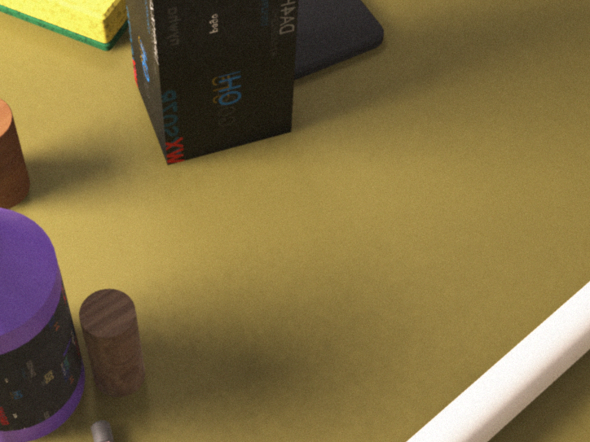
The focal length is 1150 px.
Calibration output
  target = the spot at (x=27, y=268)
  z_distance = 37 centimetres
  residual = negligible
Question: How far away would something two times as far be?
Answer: 74 centimetres.

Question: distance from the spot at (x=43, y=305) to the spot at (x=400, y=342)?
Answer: 15.6 centimetres.

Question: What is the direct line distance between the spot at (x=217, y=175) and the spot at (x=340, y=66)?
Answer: 8.7 centimetres.

